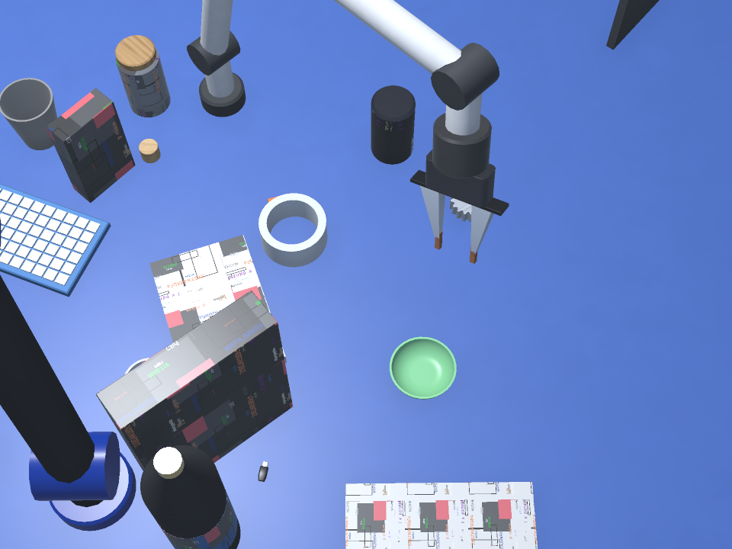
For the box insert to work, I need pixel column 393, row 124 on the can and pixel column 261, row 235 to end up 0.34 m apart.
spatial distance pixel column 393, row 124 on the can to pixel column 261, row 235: 0.25 m
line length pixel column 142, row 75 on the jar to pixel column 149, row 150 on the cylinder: 0.12 m
